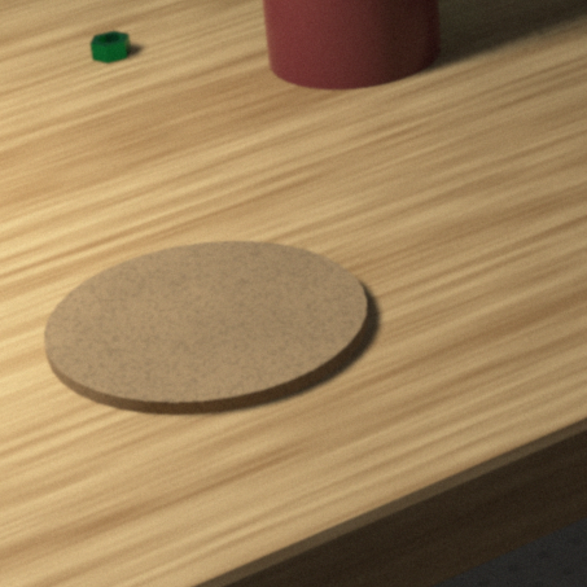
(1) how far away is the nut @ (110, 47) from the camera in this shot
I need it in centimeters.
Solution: 79.8 cm
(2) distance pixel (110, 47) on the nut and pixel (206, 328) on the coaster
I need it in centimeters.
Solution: 21 cm
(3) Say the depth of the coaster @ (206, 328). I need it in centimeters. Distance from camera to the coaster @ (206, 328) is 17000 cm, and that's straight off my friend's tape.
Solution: That 17000 cm doesn't fit this picture. I'd estimate 61.6 cm.
